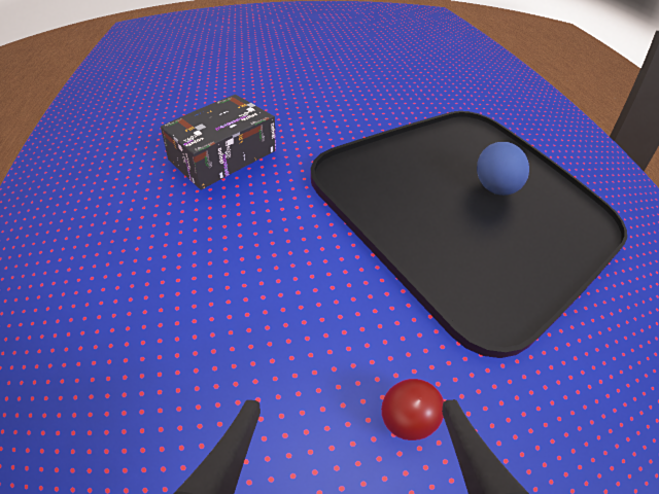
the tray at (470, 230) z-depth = 36.4 cm
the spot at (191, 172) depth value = 38.3 cm
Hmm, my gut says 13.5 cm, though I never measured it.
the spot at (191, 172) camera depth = 38.3 cm
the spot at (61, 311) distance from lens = 28.4 cm
